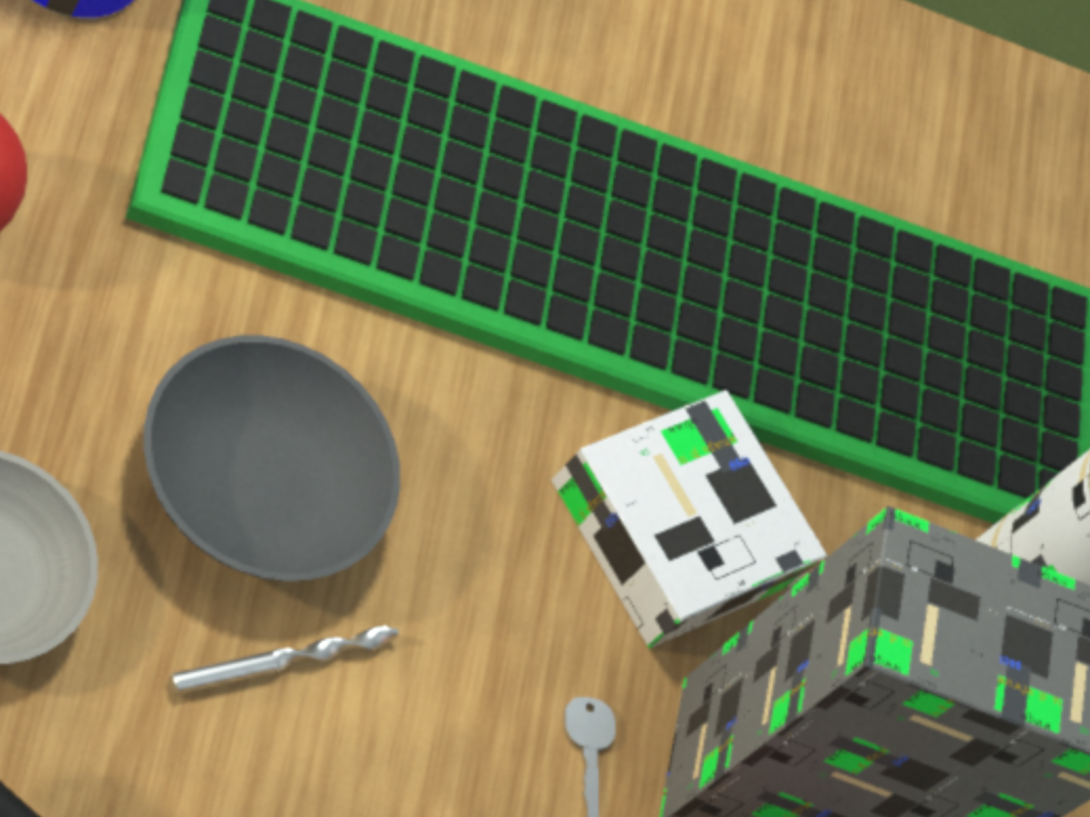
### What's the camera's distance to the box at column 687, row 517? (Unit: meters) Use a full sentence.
The z-distance from the camera to the box at column 687, row 517 is 1.25 m.

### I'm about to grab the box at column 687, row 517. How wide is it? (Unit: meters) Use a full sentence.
The physical width of the box at column 687, row 517 comes out to 0.08 m.

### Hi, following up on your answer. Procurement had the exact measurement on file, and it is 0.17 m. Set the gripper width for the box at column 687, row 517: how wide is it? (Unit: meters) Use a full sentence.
The box at column 687, row 517 has a width of 0.17 m.

